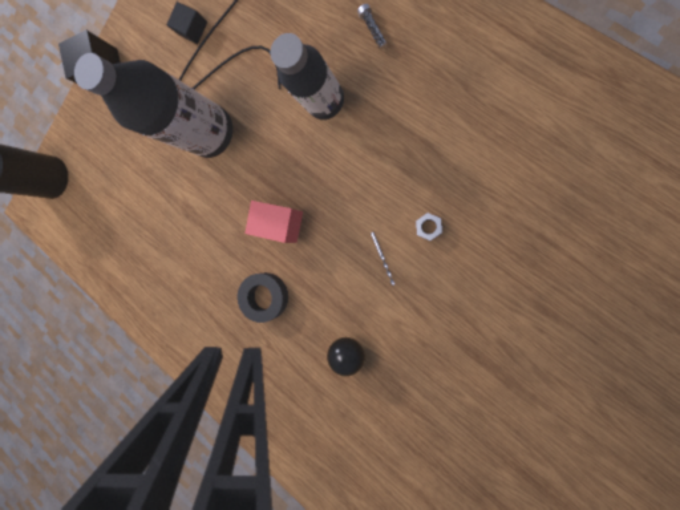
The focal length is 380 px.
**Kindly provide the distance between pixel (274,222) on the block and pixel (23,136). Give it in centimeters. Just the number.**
147

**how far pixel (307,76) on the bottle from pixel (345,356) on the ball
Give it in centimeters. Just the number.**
28

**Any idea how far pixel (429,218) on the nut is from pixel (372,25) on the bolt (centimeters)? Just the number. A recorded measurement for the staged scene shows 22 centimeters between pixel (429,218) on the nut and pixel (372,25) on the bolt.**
22

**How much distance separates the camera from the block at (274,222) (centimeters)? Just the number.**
42

